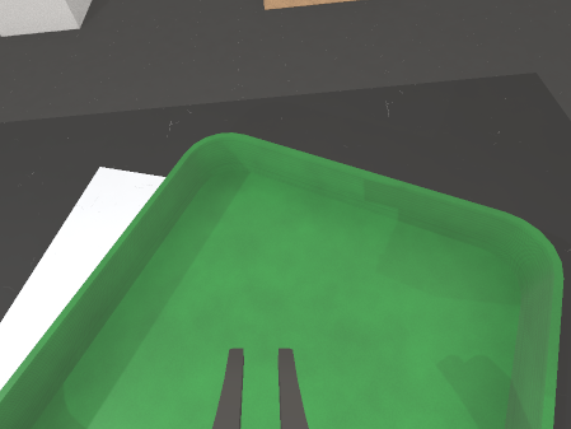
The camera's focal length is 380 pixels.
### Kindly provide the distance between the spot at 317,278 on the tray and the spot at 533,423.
12.7 cm

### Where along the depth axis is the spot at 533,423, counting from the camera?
17.5 cm

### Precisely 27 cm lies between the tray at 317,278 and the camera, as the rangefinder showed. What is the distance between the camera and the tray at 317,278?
27 cm

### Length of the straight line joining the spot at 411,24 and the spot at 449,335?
185.2 cm

